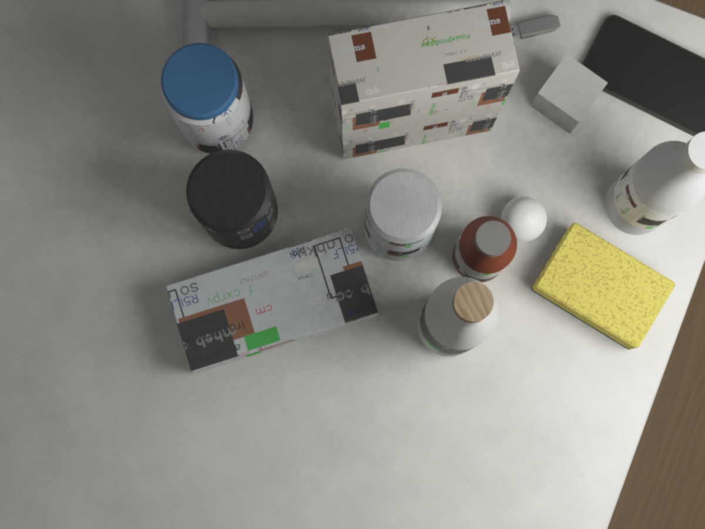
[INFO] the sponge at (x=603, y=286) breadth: 76 mm.
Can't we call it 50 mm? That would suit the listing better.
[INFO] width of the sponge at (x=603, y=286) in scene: 76 mm.
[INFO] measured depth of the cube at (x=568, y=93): 1096 mm.
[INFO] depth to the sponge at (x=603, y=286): 1087 mm.
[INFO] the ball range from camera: 1085 mm.
